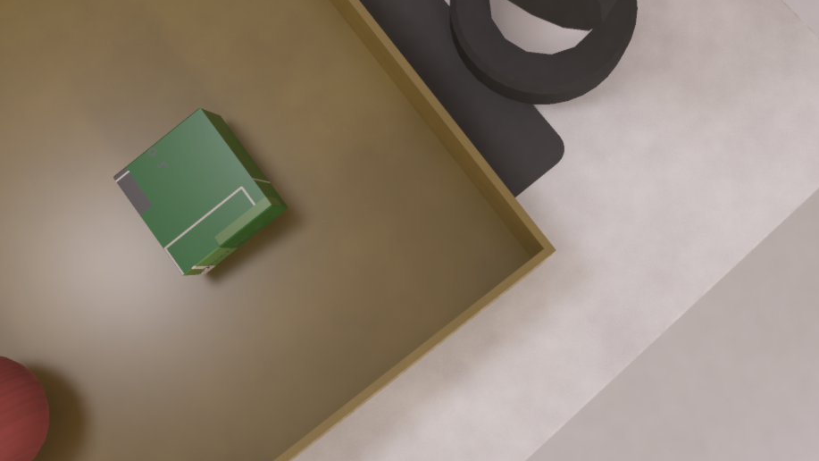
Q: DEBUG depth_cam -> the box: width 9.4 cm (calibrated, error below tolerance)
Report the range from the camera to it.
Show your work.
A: Physical size = 9.4 cm (given)
Opposite edges: (150, 229), (249, 155)
Size in the image = √((249 - 150)² + (229 - 155)²) = 124 px
Focal length ≈ 1030 px
Distance = focal length · physical size / size in the image = 1030 · 9.4 / 124 = 78.1 cm
